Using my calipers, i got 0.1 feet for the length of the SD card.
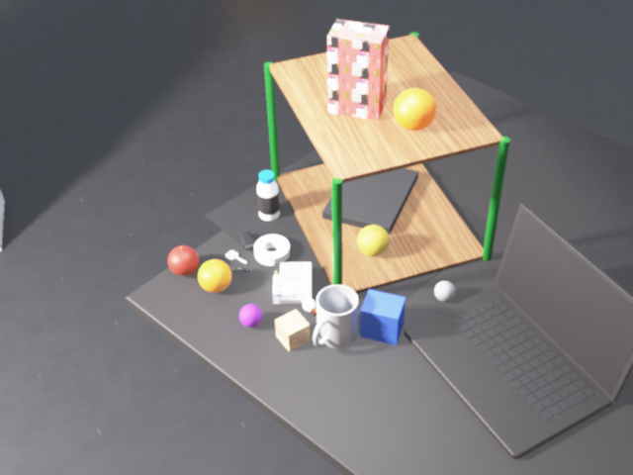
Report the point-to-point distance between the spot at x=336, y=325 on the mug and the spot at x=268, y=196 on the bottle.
about 1.2 feet
